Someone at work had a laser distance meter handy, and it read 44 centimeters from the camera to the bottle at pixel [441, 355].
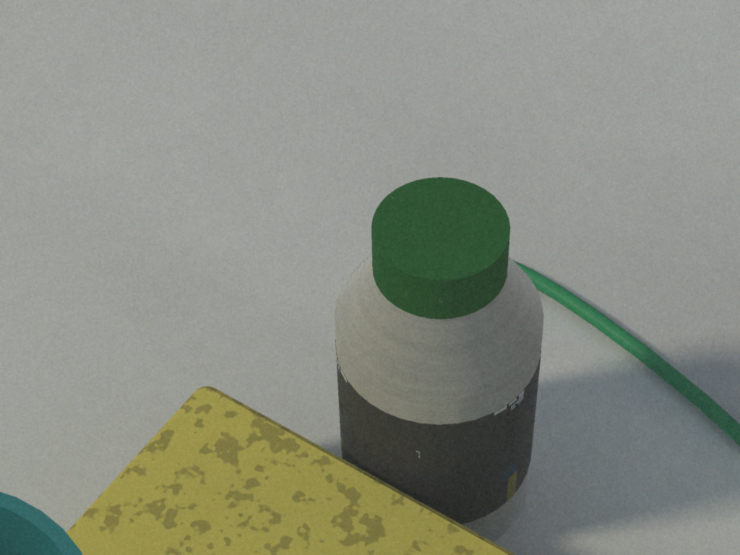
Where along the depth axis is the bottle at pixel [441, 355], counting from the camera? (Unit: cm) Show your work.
Depth = 44.0 cm, as given
No estimate is needed, so the answer is 44.0 cm.
